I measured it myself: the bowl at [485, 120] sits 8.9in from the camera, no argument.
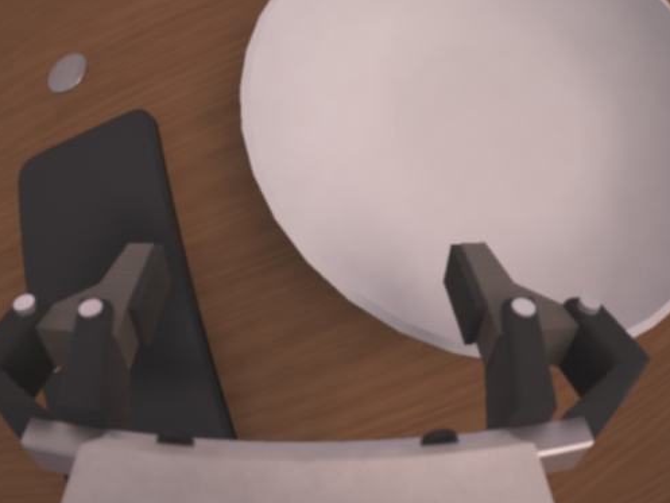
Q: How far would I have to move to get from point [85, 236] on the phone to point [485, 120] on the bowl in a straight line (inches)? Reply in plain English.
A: 8.5in
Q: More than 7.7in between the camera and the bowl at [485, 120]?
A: Yes.
